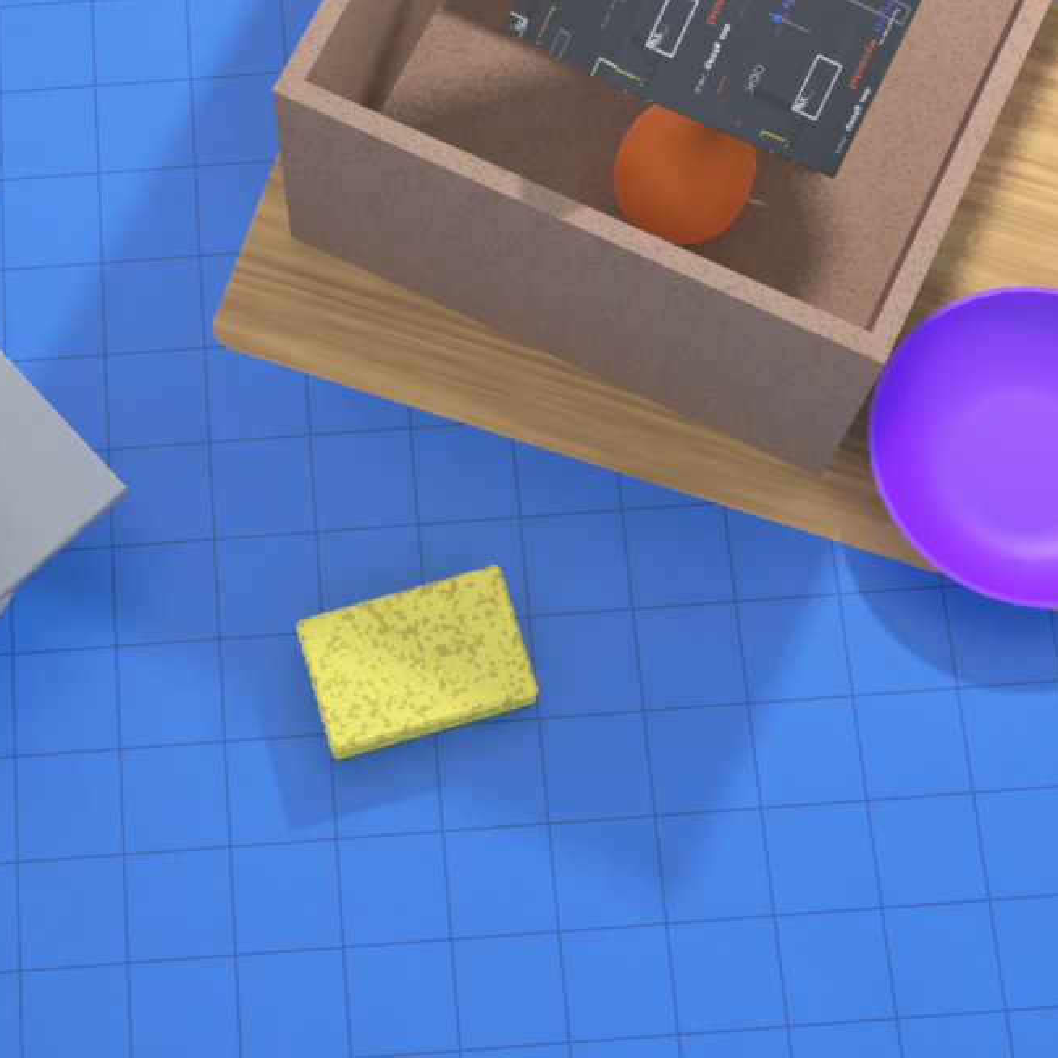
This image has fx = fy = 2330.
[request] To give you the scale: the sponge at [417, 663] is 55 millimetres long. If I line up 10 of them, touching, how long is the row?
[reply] 550 millimetres.
